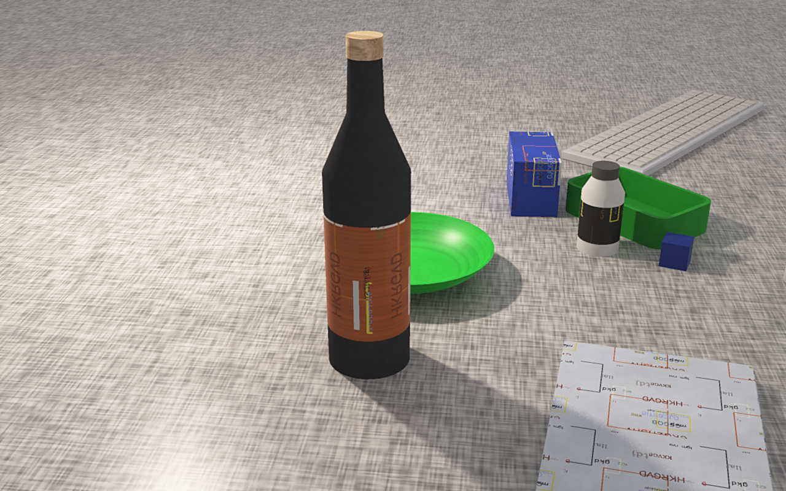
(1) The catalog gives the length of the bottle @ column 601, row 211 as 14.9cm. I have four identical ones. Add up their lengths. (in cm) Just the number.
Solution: 59.6
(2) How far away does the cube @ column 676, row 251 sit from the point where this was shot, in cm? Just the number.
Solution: 135.7
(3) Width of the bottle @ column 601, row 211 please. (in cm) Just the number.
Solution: 6.4
